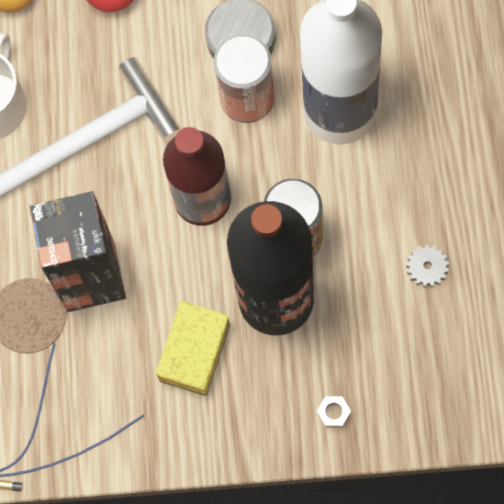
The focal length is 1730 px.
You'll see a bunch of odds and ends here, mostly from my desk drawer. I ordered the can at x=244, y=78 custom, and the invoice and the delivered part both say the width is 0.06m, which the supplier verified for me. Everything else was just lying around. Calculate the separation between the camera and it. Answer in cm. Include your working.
True span = 6.0 cm (as stated)
Opposite edges: (217, 81), (272, 76)
Span in the image = sqrt((272 - 217)^2 + (81 - 76)^2) = 55 px
Depth = focal length * true span / span in the image = 1730 * 6.0 / 55 = 188.7 cm
